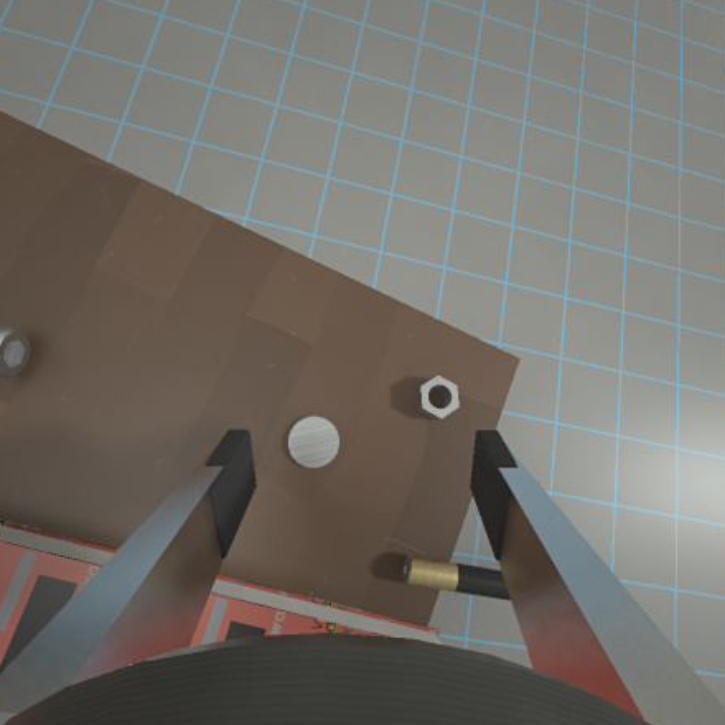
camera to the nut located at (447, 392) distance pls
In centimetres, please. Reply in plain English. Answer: 17.6 cm or so.
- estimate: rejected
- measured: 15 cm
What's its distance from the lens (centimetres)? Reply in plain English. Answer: Depth: 15 cm.
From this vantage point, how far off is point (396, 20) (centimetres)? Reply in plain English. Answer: 19.3 cm.
